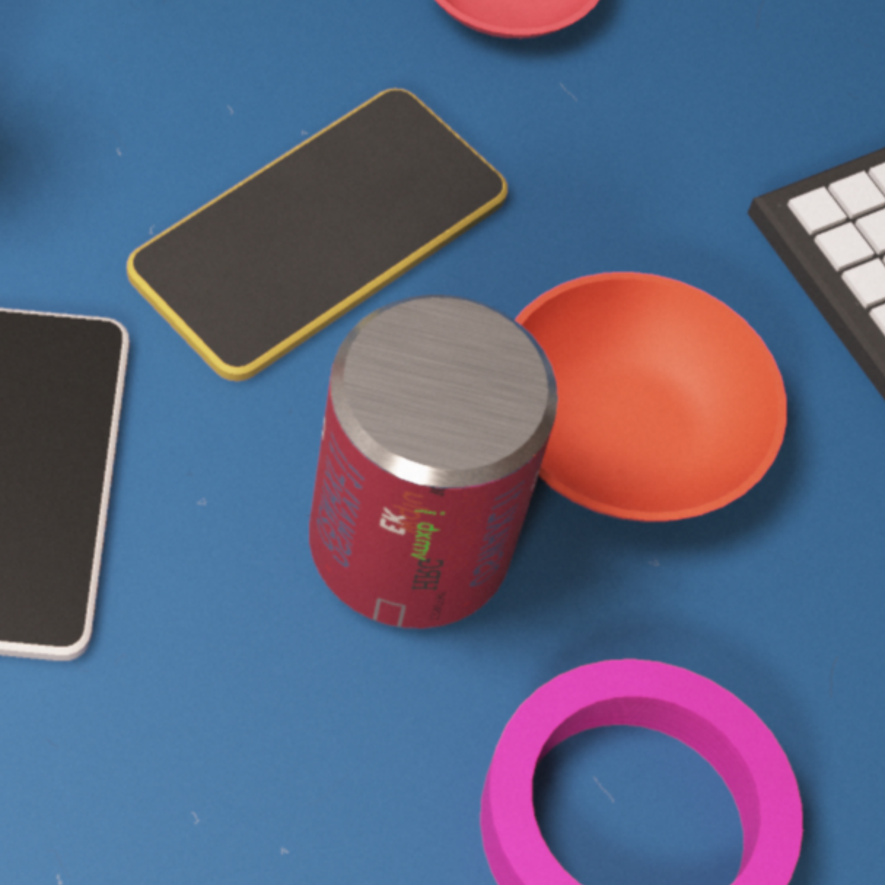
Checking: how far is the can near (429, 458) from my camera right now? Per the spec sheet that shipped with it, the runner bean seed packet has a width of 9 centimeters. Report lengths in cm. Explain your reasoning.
Real size ≈ 7.2 cm
Edges: (323, 428), (531, 494)
Apparent size = √((531 - 323)² + (494 - 428)²) = 218 px
Focal length ≈ 2220 px
Distance from the camera = focal length · real size / apparent size = 2220 · 7.2 / 218 = 73.3 cm
